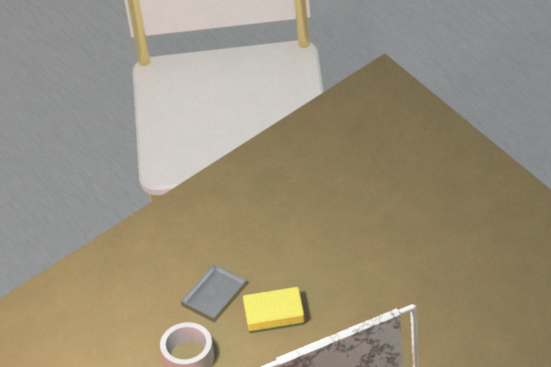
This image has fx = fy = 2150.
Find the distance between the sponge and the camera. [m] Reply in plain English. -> 4.03 meters, roughly.
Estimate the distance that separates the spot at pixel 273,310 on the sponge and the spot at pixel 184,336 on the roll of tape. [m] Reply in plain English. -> It's about 0.17 meters.
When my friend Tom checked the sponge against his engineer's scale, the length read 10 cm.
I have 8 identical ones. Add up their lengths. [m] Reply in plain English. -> Going by the figure you gave, it's 0.8 meters.
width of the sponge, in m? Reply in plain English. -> 0.07 meters wide.
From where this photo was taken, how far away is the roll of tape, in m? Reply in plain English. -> The depth is 3.85 meters.
